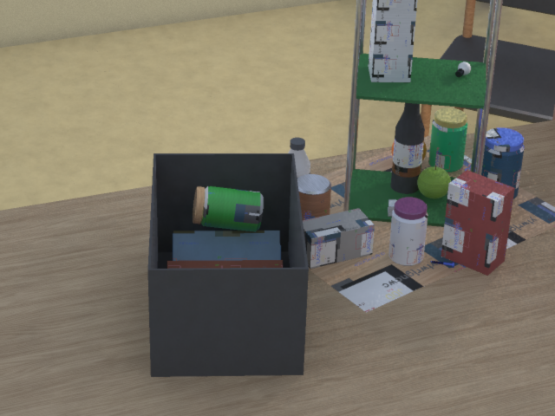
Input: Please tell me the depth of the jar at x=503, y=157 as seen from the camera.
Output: 2.77 m
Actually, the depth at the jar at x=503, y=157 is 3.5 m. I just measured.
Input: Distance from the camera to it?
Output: 3.5 m
